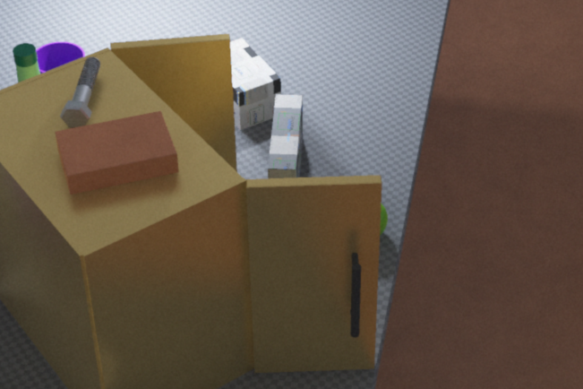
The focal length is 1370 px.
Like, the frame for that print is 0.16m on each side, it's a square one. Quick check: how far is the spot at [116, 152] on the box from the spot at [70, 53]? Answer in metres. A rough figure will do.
As the crow flies, the spot at [116, 152] on the box to the spot at [70, 53] is 0.6m.
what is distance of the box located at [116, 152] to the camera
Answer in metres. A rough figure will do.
The range from the camera to the box located at [116, 152] is 1.5m.
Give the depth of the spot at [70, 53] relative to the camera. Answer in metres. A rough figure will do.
The distance from the camera to the spot at [70, 53] is 2.1m.
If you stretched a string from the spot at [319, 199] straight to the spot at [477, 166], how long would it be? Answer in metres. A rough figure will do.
From the spot at [319, 199] to the spot at [477, 166] it is 1.6m.
